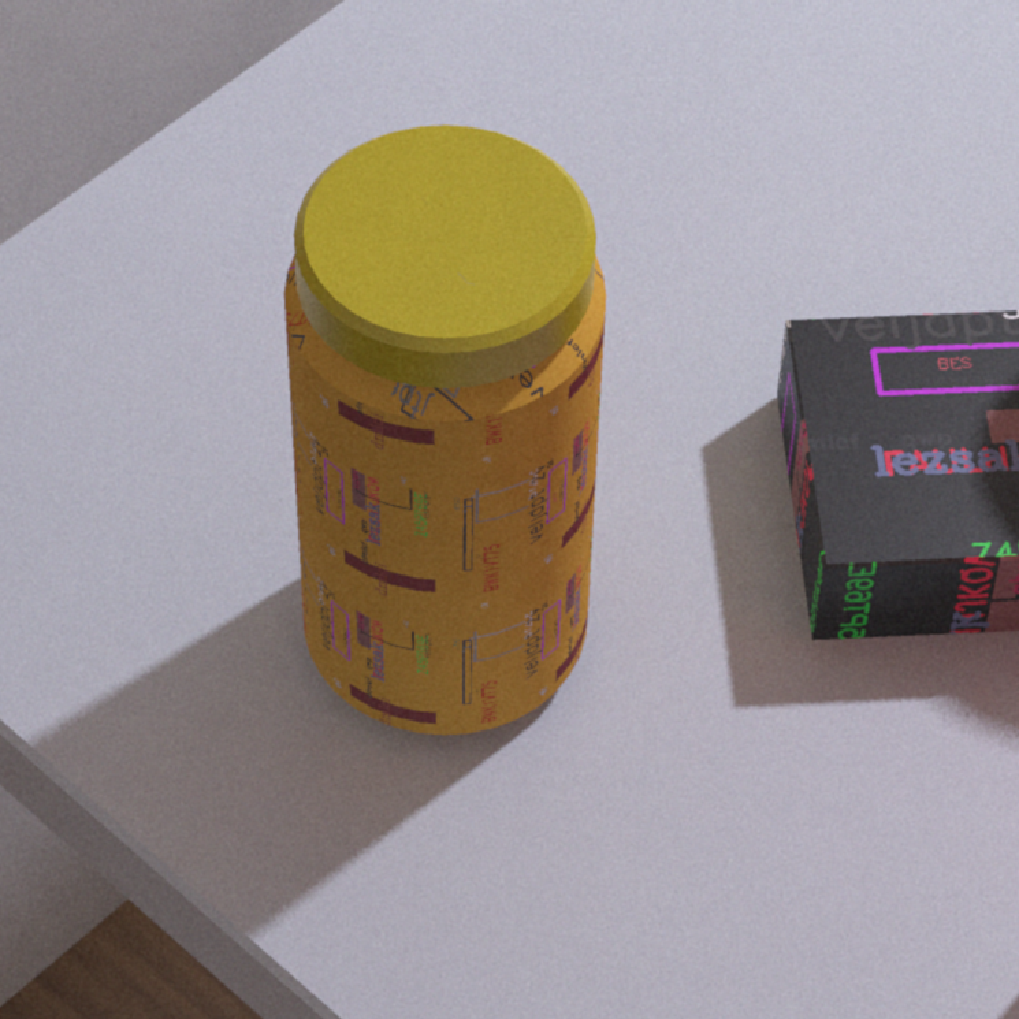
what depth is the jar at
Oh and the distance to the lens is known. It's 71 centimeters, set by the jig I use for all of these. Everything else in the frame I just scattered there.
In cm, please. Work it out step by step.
Distance = 71.0 cm (your figure)
There's nothing to calculate: the depth is 71.0 cm.
